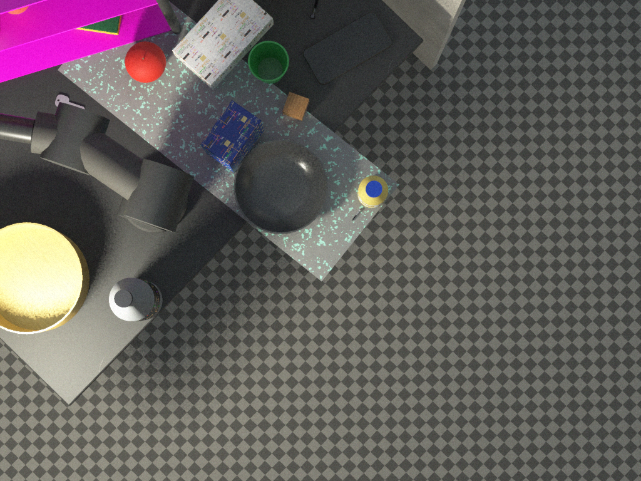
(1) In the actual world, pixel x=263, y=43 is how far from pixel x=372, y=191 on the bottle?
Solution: 0.33 m.
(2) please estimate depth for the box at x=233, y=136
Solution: 2.96 m.
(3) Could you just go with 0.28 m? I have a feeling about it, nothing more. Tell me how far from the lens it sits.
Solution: 2.96 m.
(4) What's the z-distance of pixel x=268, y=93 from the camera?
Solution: 3.13 m.
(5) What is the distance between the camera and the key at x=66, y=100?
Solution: 3.13 m.
